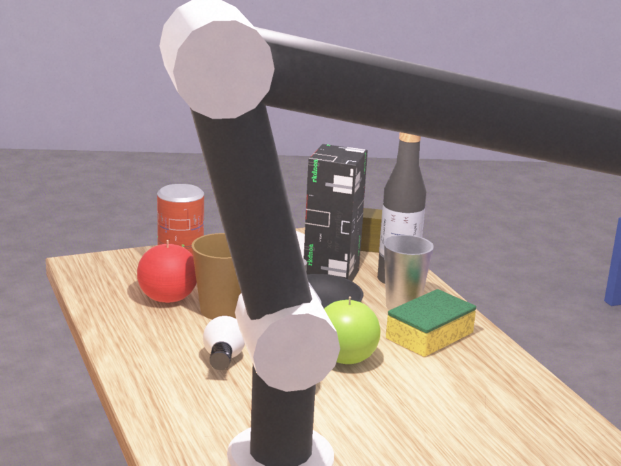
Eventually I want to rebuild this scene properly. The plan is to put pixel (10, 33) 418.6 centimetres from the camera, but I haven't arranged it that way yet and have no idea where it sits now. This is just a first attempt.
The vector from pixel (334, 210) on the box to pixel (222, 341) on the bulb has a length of 28.7 centimetres.
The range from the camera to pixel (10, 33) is 372.1 centimetres.
